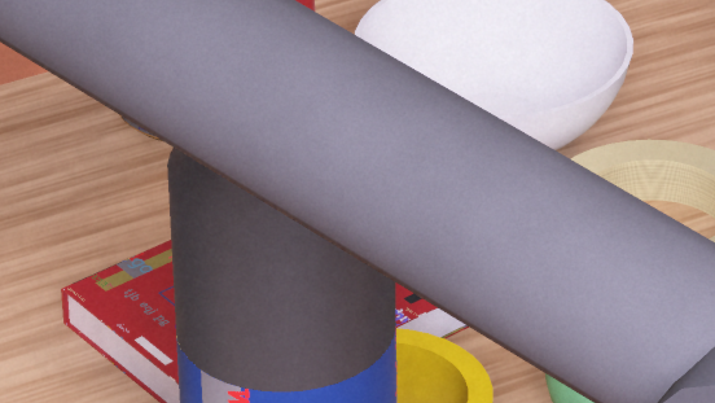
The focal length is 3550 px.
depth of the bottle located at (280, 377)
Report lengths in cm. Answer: 138.2 centimeters.
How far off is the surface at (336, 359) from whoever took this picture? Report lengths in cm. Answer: 138.3 centimeters.
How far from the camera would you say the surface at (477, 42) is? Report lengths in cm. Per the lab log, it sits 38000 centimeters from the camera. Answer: That 38000 centimeters doesn't fit this picture. I'd estimate 185 centimeters.
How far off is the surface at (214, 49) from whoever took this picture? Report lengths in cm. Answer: 116.5 centimeters.
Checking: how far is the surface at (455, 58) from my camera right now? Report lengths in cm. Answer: 184.7 centimeters.
